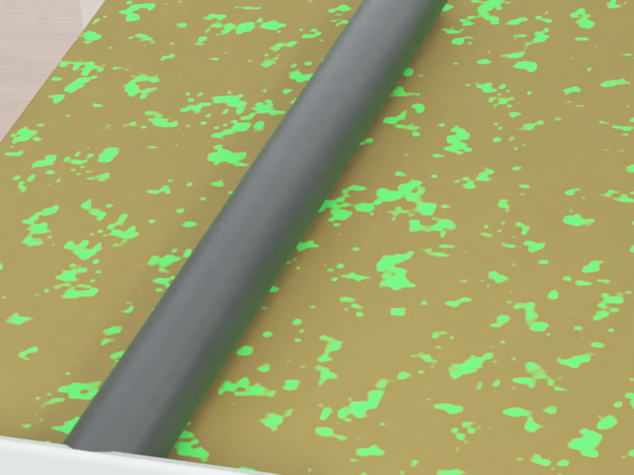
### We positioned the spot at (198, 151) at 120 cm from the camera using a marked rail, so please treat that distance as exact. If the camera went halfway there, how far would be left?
That comes to 60 cm.

